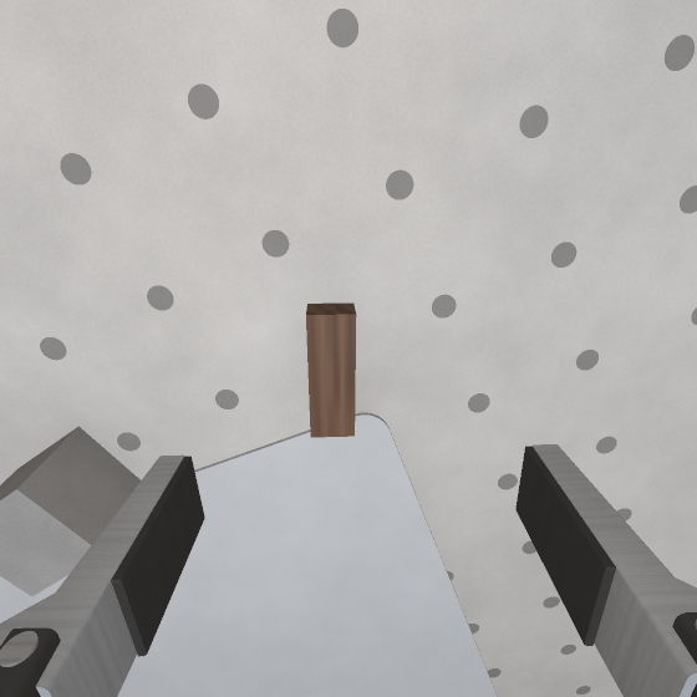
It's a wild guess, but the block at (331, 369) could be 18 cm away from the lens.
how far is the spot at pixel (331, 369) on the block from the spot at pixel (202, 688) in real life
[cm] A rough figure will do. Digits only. 25
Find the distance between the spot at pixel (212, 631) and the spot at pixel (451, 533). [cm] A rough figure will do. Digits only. 15
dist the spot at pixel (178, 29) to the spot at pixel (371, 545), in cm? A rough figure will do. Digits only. 24
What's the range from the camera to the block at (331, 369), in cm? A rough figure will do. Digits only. 16
